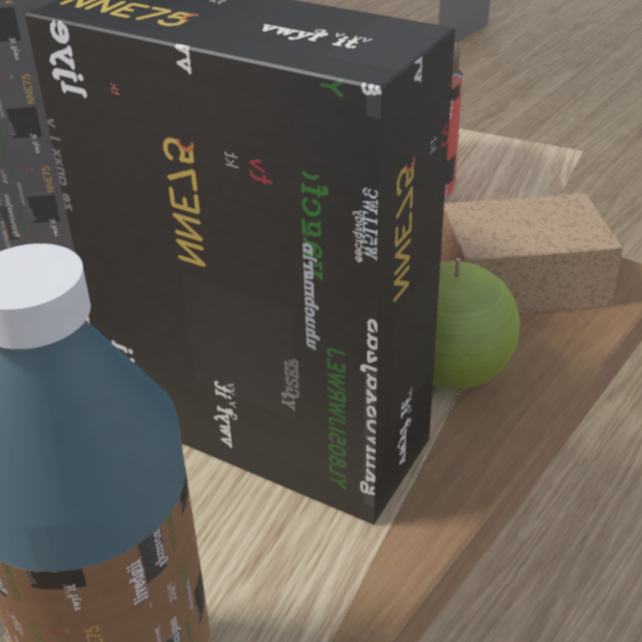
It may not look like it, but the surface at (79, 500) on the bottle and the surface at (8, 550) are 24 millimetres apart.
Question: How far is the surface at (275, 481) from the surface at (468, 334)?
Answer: 100 millimetres

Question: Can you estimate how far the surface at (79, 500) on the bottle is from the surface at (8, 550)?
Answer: It's 24 millimetres, as stated.

